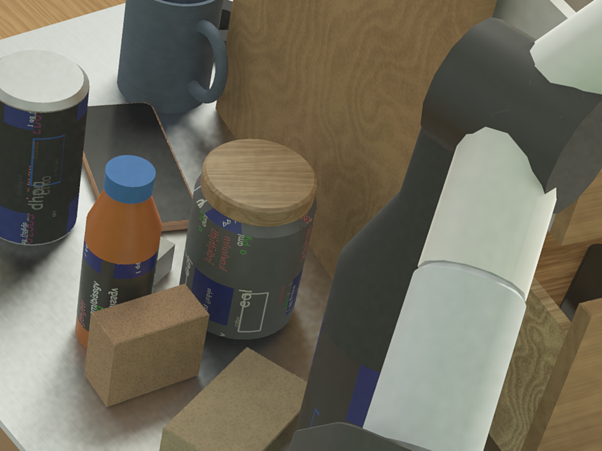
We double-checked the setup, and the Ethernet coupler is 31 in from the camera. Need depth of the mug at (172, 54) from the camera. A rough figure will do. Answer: 45 in.
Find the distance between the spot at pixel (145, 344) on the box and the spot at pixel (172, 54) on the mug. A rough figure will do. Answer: 12 in.
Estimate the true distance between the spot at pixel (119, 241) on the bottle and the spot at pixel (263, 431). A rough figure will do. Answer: 6 in.
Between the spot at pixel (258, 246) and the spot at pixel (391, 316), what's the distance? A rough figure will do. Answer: 8 in.
